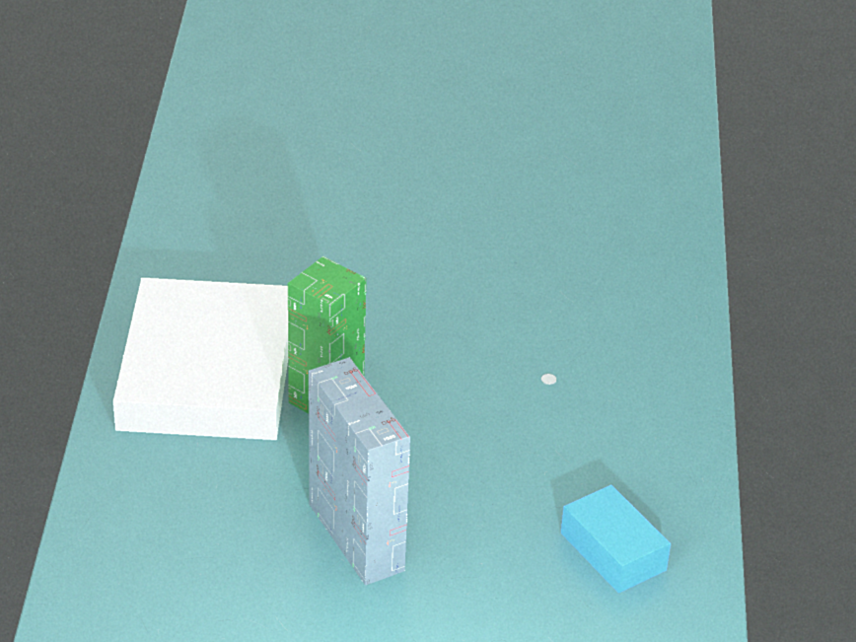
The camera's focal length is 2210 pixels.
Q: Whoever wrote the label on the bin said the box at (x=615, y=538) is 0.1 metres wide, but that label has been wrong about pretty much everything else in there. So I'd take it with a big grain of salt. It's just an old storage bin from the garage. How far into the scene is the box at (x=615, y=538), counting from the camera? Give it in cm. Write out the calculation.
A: True size ≈ 8.5 cm
Edge pixels: (590, 562), (639, 514)
Size in pixels = √((639 - 590)² + (562 - 514)²) = 69 px
Distance = focal length × true size / size in pixels = 2210 × 8.5 / 69 = 272.2 cm
